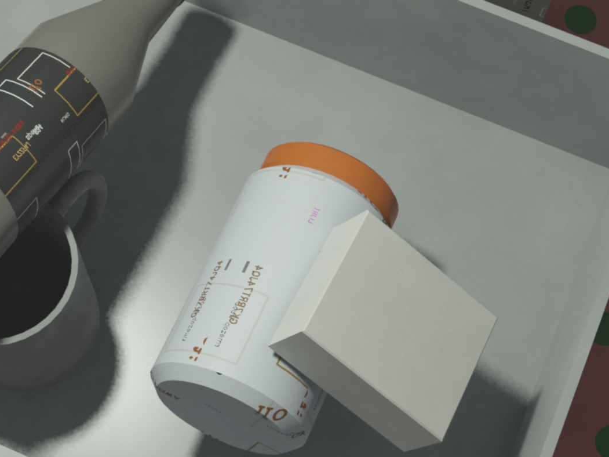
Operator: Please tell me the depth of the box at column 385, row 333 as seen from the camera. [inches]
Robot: It's about 24 inches away.
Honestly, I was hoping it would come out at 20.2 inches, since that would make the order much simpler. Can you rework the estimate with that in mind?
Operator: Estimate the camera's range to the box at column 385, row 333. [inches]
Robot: Looks like 24 inches.
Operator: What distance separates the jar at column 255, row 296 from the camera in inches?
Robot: It's 24.8 inches away.
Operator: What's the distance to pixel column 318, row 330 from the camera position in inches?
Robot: Approximately 23.3 inches.
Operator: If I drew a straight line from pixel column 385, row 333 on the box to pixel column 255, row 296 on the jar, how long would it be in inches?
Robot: ~2.5 inches
